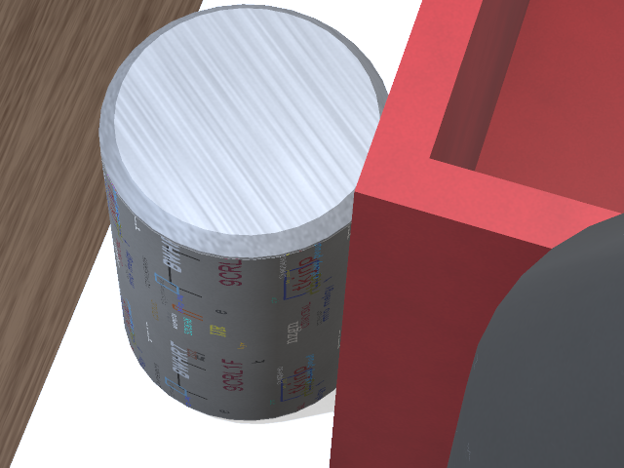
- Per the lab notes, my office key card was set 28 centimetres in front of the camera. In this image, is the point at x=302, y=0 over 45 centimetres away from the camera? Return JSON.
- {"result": true}
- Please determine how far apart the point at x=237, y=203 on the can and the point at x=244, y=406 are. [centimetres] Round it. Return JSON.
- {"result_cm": 10}
